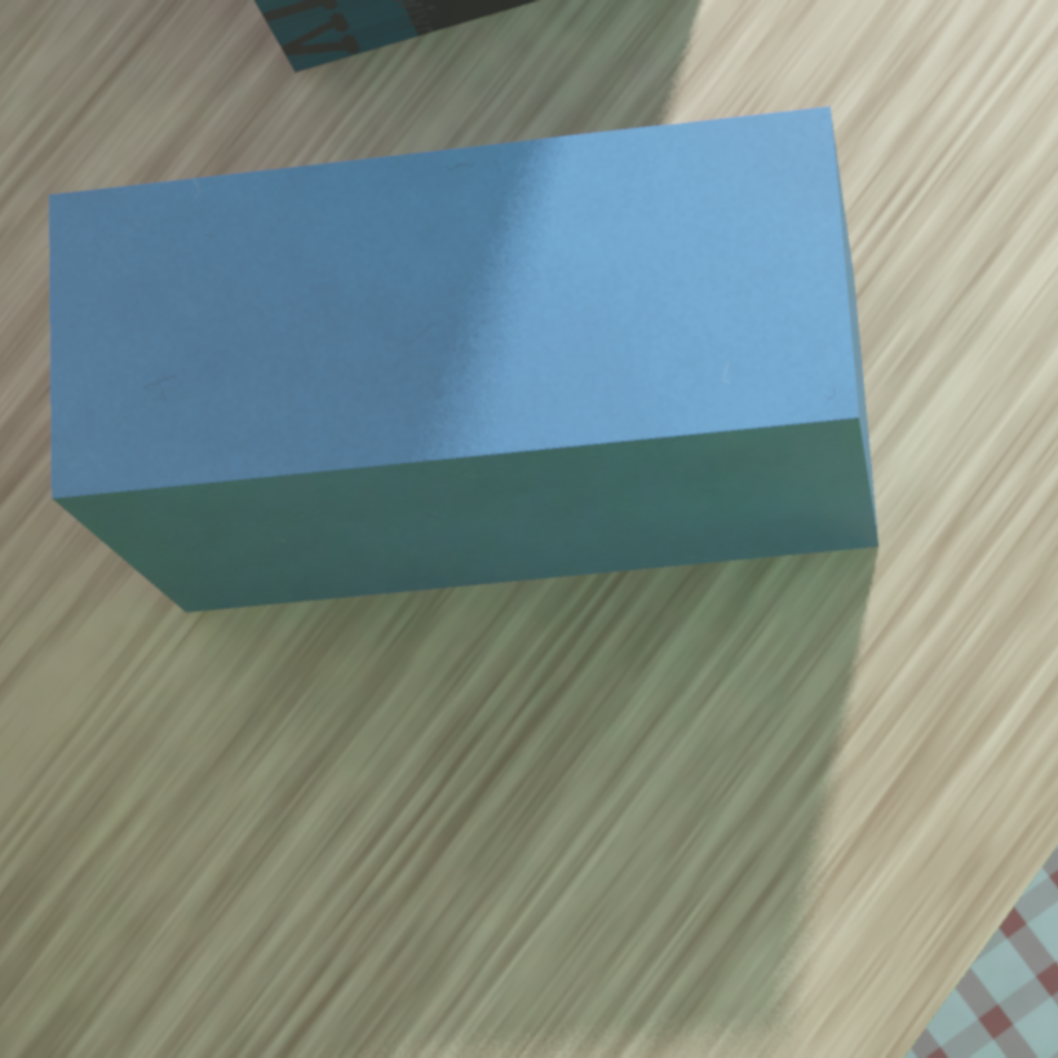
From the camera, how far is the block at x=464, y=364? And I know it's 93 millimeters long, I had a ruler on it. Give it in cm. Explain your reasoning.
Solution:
Actual size ≈ 9.3 cm (given)
Endpoints: (52, 402), (857, 326)
Size in pixels = √((857 - 52)² + (402 - 326)²) = 809 px
Focal length ≈ 2800 px
Distance = focal length · actual size / size in pixels = 2800 · 9.3 / 809 = 32.2 cm
